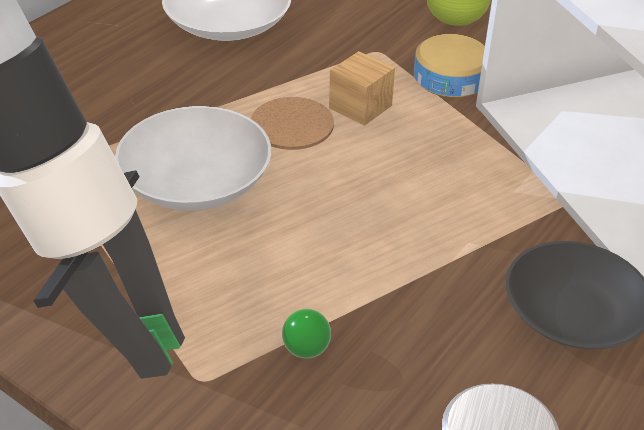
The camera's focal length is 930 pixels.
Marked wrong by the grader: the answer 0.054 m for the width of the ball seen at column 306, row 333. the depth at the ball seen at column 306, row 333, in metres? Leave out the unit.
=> 0.729
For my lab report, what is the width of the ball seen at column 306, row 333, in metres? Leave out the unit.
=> 0.039
